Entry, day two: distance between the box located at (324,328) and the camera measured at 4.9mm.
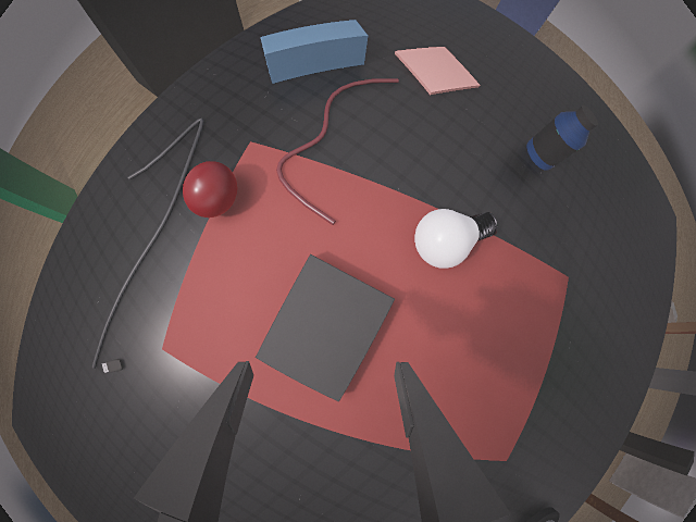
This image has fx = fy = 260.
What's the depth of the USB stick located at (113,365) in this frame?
215mm
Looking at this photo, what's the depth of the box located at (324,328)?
Roughly 225mm. The 4.9mm figure must have the wrong number or unit.
